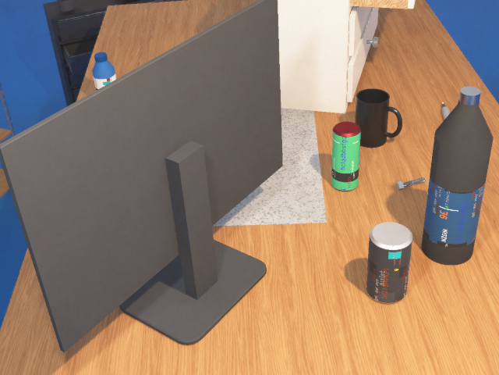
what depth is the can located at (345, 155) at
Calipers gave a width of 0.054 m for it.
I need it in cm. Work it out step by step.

Physical span ~ 5.4 cm (as stated)
Opposite edges: (332, 155), (359, 157)
Span in pixels = sqrt((359 - 332)**2 + (157 - 155)**2) = 27 px
Focal length ~ 690 px
Depth = focal length * physical span / span in pixels = 690 * 5.4 / 27 = 138.0 cm
